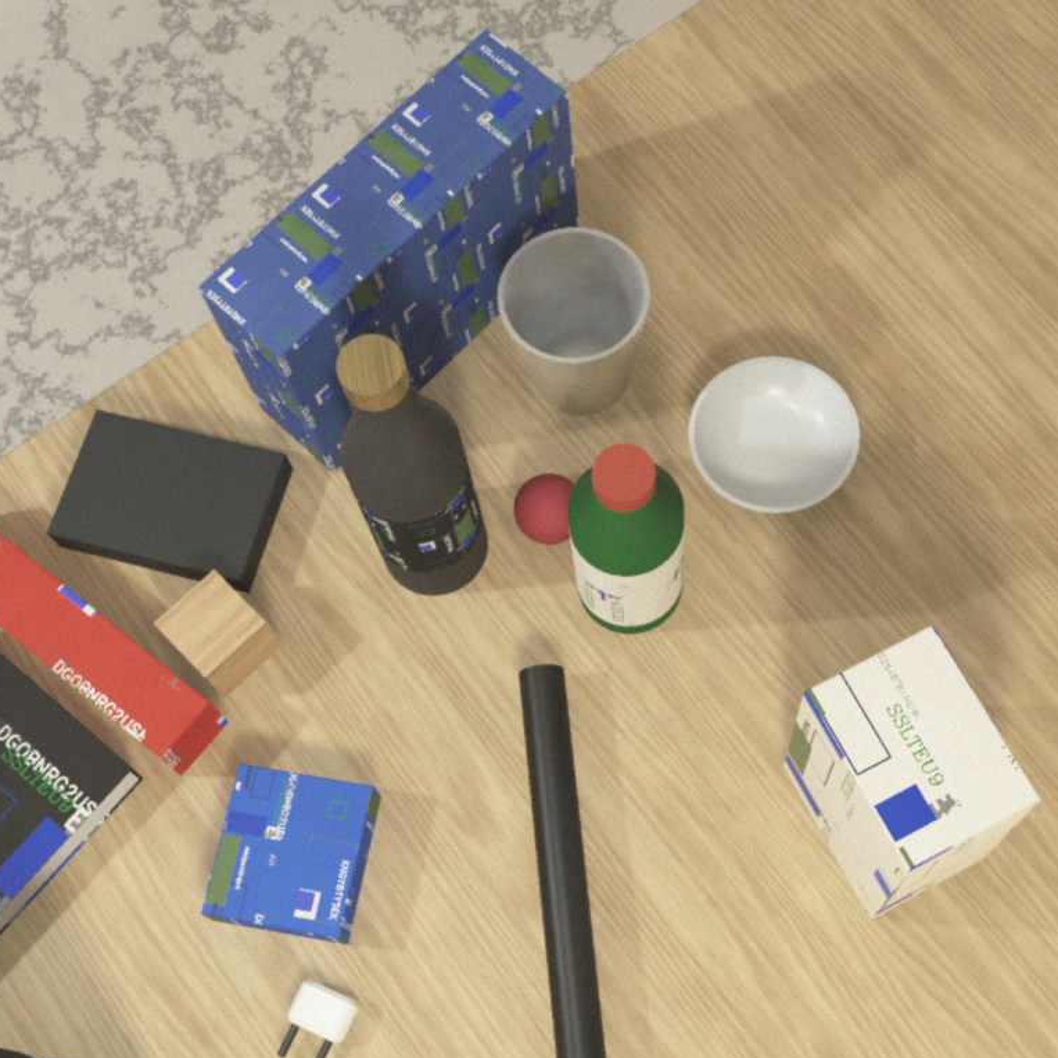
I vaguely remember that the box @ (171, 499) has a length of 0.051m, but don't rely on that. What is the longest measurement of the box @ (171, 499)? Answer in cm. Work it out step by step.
Depth ≈ 97.1 cm
Edge pixels: (70, 474), (272, 525)
Size in pixels = √((272 − 70)² + (525 − 474)²) = 208 px
Focal length ≈ 1730 px
True size = depth × size in pixels / focal length = 97.1 × 208 / 1730 = 11.7 cm
